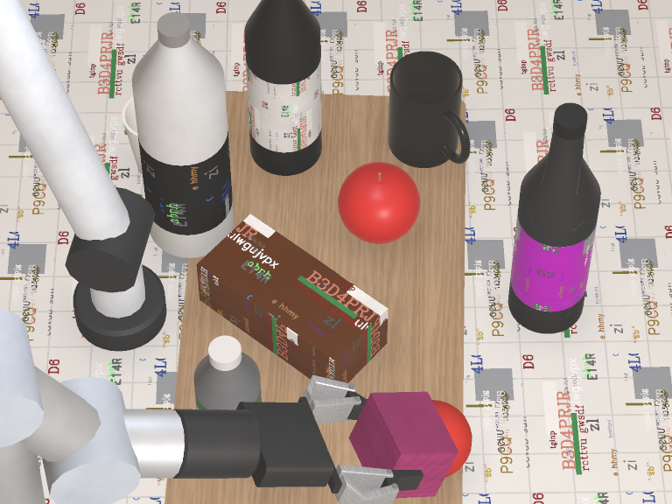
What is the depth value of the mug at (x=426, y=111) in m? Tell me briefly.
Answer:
2.27 m or so.
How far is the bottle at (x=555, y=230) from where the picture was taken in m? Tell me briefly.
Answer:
2.09 m, roughly.
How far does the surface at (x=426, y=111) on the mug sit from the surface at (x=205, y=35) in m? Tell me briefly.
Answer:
About 0.32 m.
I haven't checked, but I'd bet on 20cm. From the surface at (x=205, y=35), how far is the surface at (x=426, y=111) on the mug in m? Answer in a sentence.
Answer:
It comes to 0.32 m.
